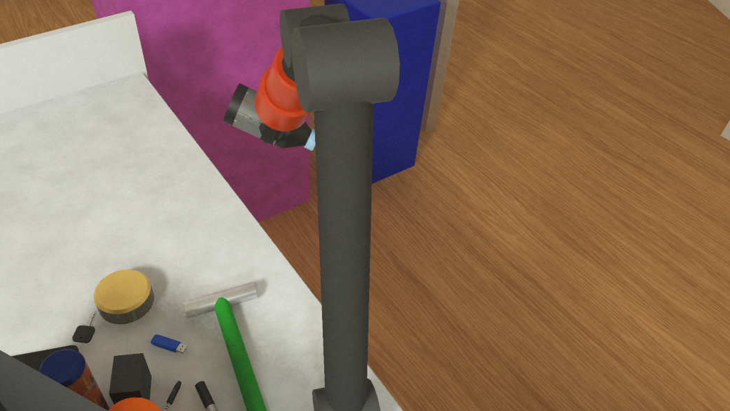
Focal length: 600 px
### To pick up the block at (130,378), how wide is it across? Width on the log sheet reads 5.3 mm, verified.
It looks closer to 5.3cm, so I'd double-check that 5.3 mm.

